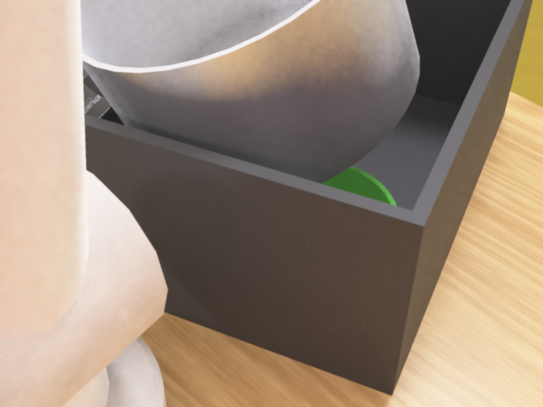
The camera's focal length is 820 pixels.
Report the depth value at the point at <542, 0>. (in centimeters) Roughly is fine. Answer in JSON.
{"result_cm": 214}
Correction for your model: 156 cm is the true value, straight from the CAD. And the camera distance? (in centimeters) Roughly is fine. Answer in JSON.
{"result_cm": 156}
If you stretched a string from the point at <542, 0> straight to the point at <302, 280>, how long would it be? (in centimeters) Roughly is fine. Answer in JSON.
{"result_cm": 144}
